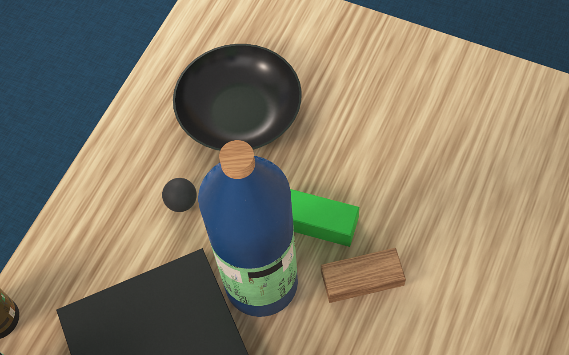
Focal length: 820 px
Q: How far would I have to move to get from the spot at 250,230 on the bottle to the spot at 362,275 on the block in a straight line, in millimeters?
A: 246 millimeters
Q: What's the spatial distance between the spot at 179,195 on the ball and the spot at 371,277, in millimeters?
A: 251 millimeters
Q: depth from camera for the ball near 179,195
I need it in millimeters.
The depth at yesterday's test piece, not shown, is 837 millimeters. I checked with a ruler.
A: 996 millimeters
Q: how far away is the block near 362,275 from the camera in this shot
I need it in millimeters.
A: 954 millimeters
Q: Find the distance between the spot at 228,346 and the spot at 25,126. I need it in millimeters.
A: 1157 millimeters
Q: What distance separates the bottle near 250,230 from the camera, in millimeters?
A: 752 millimeters
